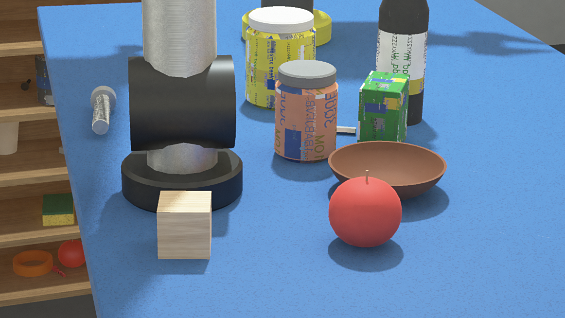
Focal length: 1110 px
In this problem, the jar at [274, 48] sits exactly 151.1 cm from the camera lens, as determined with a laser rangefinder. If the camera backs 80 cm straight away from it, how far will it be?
That would be 231.1 cm.

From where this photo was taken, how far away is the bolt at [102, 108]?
146.7 cm from the camera.

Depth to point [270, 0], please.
That's 183.3 cm.

